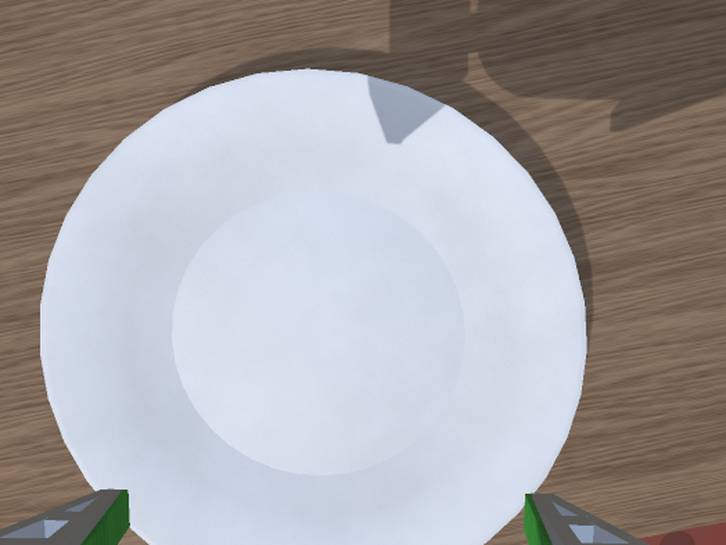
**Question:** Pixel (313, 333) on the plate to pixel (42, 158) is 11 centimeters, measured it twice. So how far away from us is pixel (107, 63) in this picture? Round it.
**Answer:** About 23 centimeters.

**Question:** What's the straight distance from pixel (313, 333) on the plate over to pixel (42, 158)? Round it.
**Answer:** 11 centimeters.

